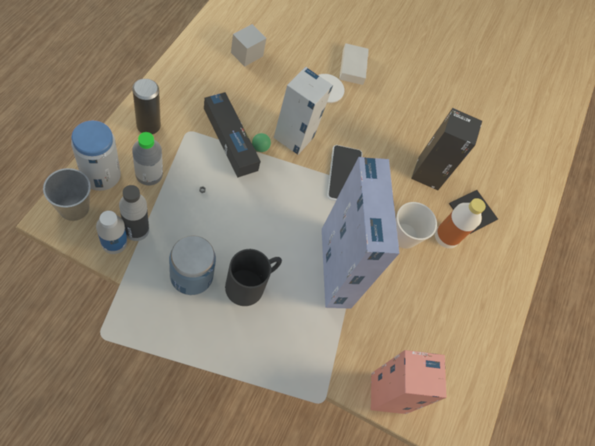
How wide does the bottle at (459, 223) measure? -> 2.3 inches
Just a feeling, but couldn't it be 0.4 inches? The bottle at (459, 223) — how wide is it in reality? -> 2.3 inches
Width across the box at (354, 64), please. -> 2.5 inches
